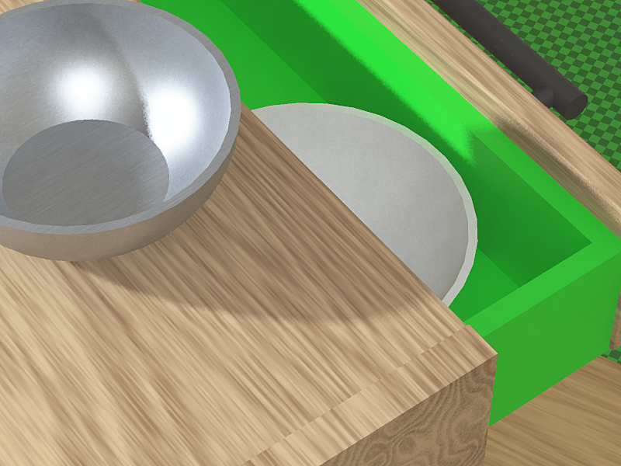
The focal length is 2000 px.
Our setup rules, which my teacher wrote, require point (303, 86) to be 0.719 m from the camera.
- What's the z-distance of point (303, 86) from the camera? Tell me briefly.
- 0.745 m from the camera.
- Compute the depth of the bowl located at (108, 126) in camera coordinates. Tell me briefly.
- Roughly 0.619 m.
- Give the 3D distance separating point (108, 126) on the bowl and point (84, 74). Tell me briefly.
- Close to 0.018 m.
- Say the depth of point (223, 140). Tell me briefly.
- Roughly 0.59 m.
